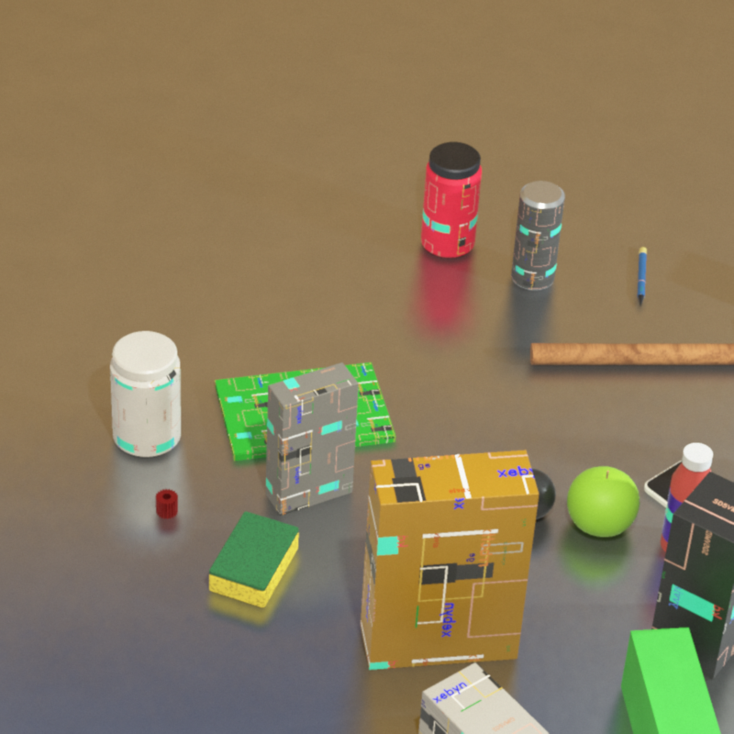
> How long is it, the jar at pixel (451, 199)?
around 0.15 m
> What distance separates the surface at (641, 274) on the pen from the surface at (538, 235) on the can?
0.16 m or so.
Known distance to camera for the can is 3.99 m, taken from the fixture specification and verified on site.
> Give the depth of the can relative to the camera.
You said it's 3.99 m.
